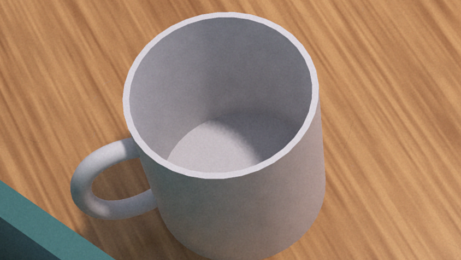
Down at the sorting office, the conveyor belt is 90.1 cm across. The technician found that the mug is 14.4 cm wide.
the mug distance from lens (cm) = 81.1
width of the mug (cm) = 14.4
